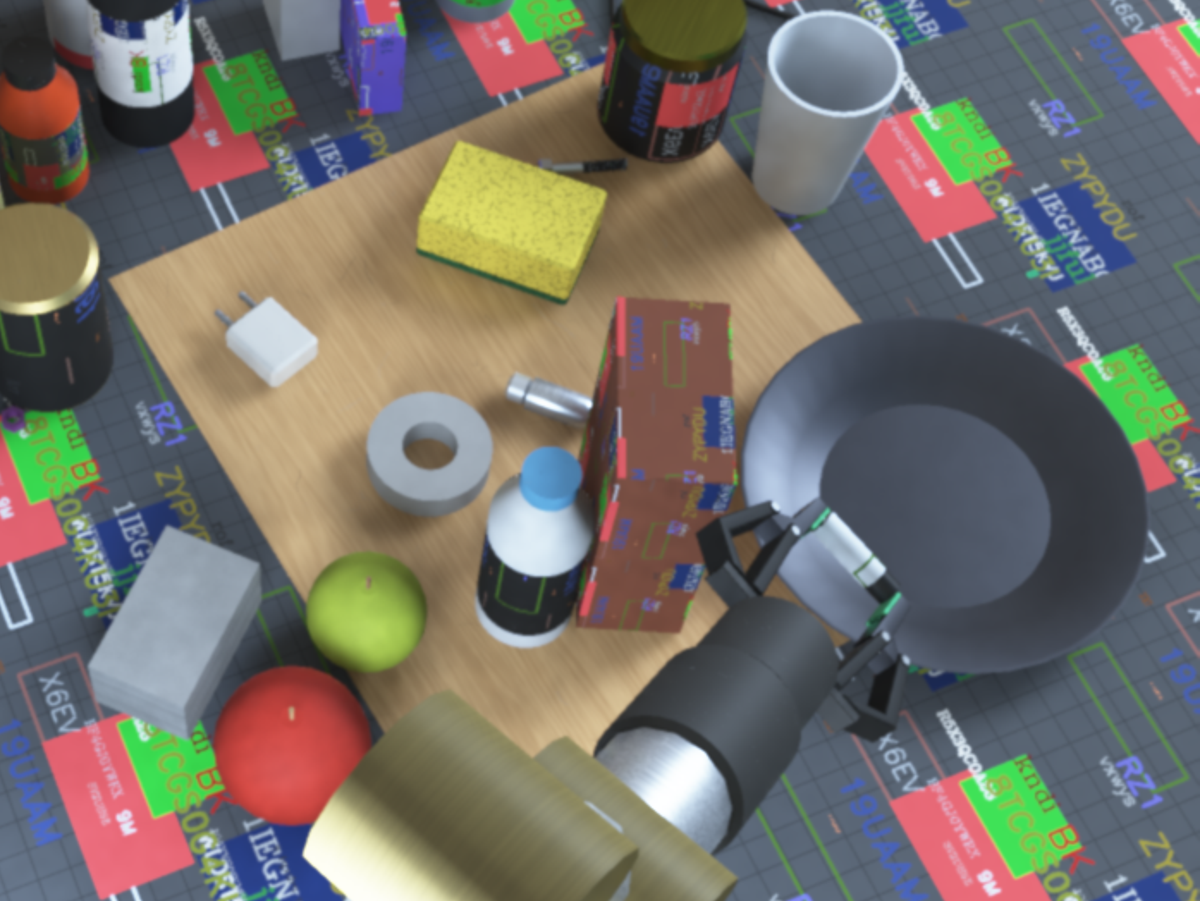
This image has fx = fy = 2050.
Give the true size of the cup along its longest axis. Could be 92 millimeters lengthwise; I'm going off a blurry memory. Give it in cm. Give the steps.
Distance from the camera ≈ 124.2 cm
Edges: (759, 195), (861, 20)
Size in the image = sqrt((861 - 759)^2 + (195 - 20)^2) = 203 px
Real size = distance from the camera * size in the image / focal length = 124.2 * 203 / 2050 = 12.3 cm
